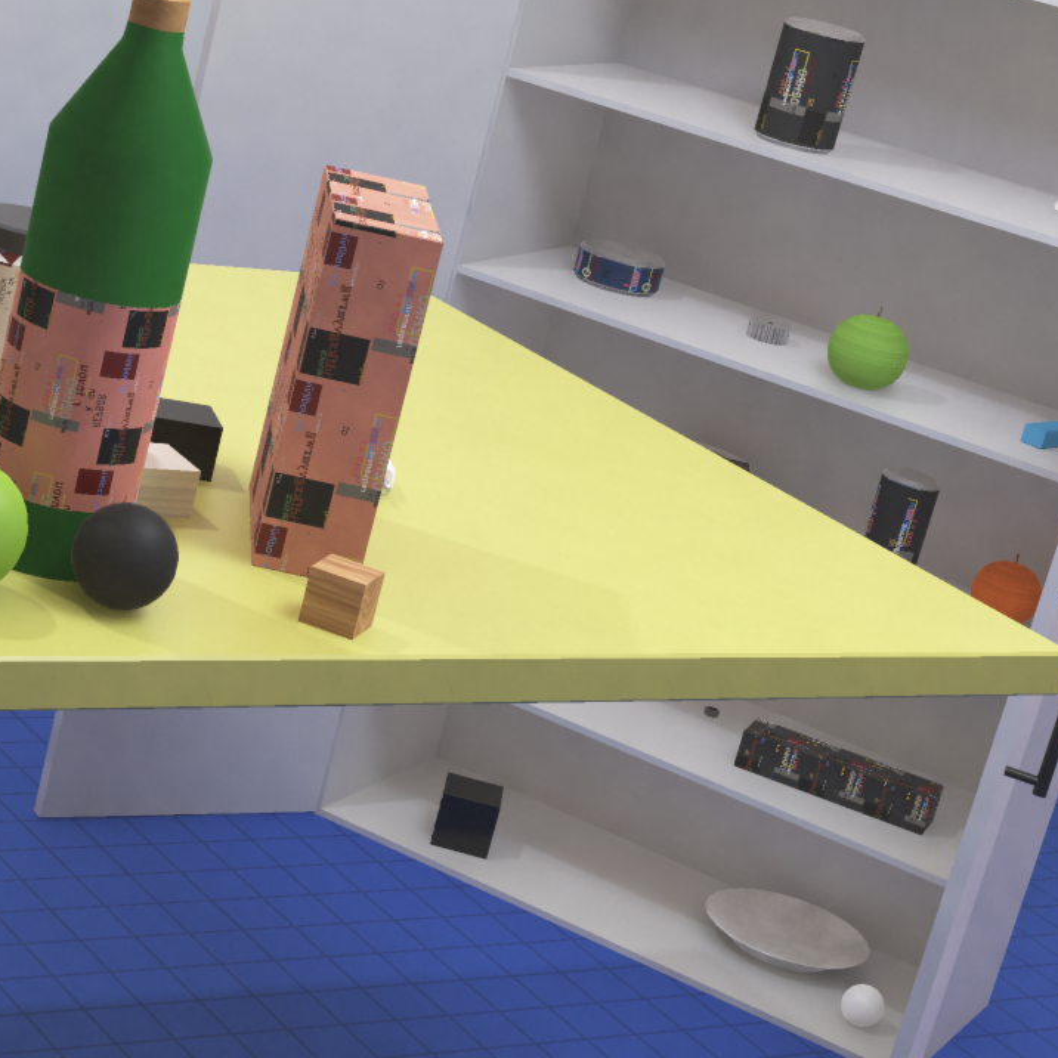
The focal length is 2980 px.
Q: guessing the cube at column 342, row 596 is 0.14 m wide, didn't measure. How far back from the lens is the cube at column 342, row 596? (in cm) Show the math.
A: Physical size ≈ 3.9 cm
Edges: (306, 585), (375, 608)
Size in pixels = √((375 − 306)² + (608 − 585)²) = 73 px
Distance = focal length × physical size / size in pixels = 2980 × 3.9 / 73 = 159.2 cm
